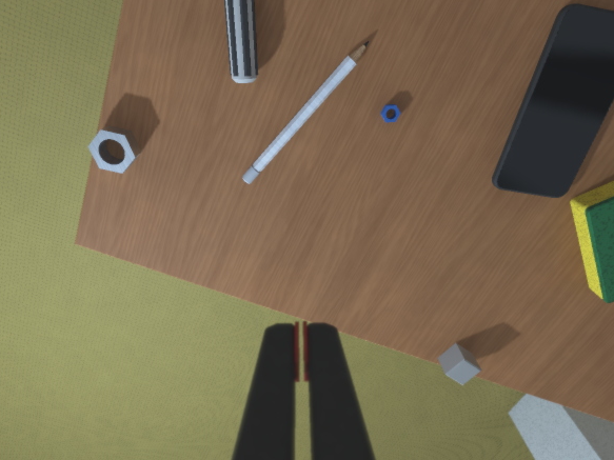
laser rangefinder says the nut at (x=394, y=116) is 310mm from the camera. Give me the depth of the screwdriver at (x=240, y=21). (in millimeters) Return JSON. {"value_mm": 266}
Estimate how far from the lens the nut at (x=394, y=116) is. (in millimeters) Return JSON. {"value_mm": 310}
